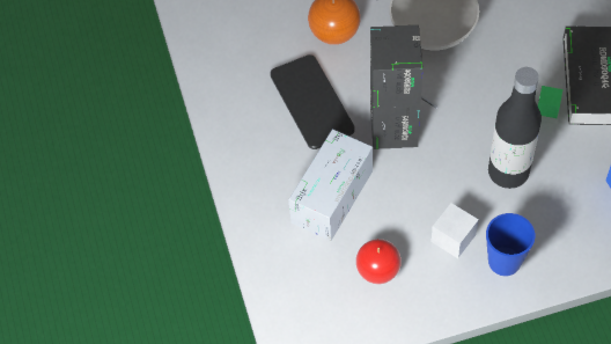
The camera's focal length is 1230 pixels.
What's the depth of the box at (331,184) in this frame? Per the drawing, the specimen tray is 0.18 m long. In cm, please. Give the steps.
True size: about 14.3 cm
Endpoints: (304, 229), (357, 140)
Size in pixels = sqrt((357 - 304)^2 + (229 - 140)^2) = 104 px
Distance = focal length * true size / size in pixels = 1230 * 14.3 / 104 = 169.1 cm
